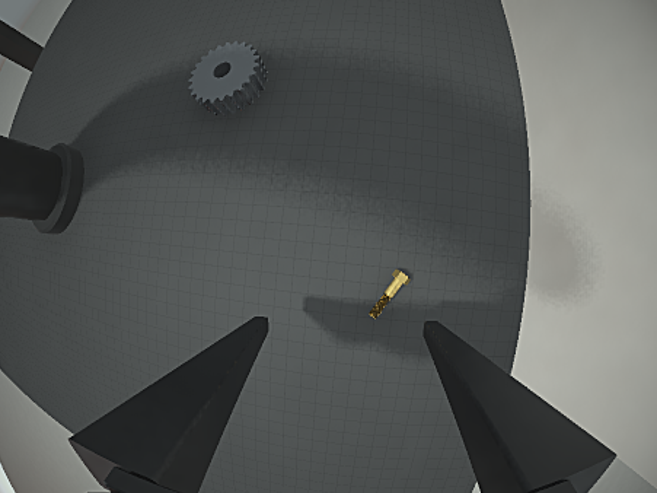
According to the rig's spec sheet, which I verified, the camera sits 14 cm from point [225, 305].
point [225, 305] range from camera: 14 cm
